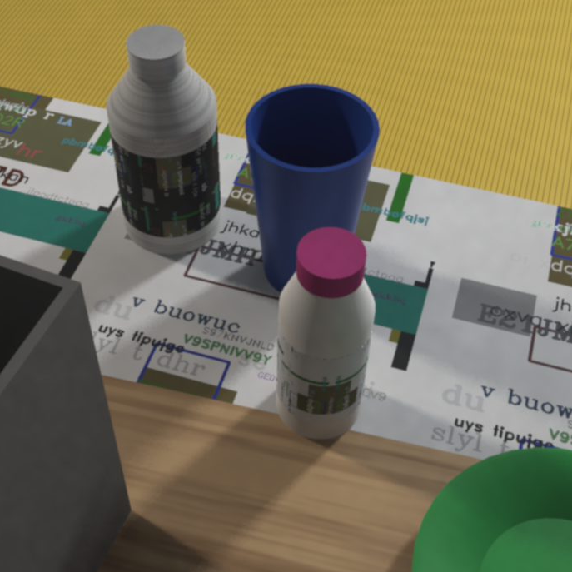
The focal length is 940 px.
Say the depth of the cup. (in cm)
About 46.5 cm.
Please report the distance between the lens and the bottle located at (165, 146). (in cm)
About 49.8 cm.
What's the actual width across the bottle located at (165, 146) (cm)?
About 5.8 cm.
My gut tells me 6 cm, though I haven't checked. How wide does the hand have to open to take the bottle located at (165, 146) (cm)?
About 5.8 cm.
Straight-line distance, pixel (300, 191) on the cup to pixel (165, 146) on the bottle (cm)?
About 8.3 cm.
